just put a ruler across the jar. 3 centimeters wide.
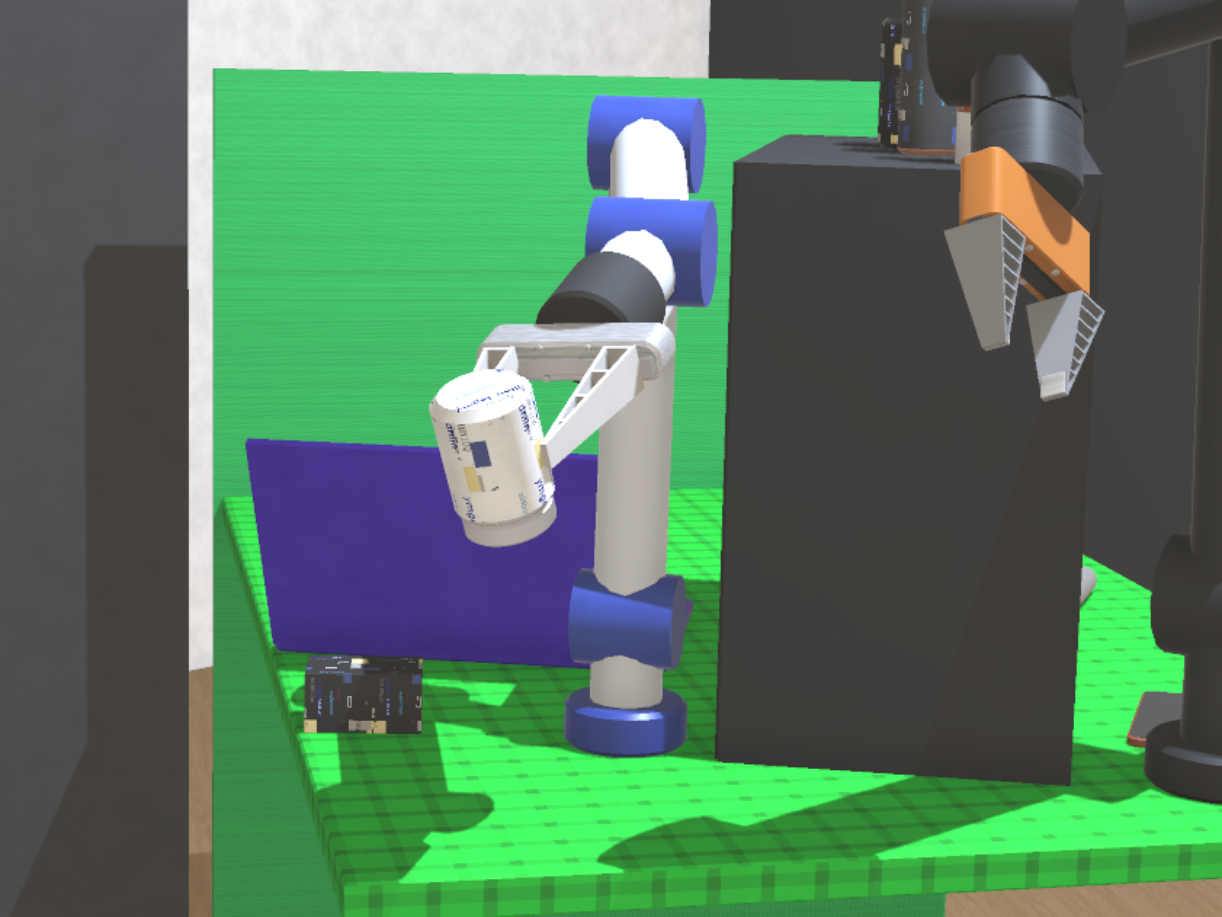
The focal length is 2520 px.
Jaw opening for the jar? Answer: 3 centimeters
